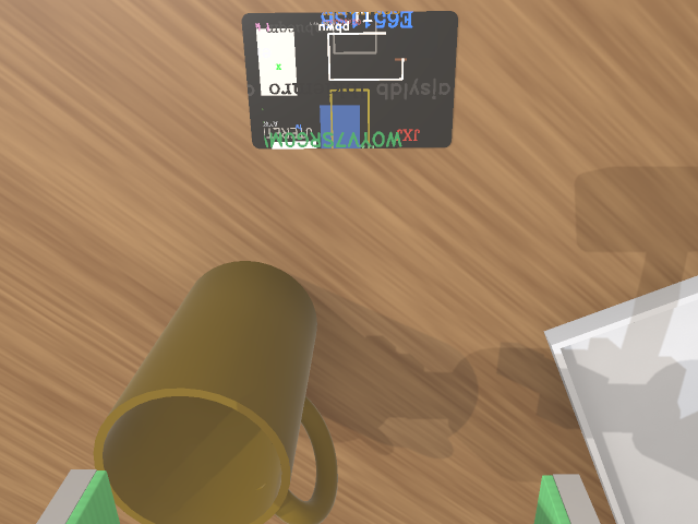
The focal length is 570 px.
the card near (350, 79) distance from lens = 23.5 centimetres
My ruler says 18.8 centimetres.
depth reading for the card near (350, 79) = 18.8 centimetres
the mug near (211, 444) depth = 19.6 centimetres
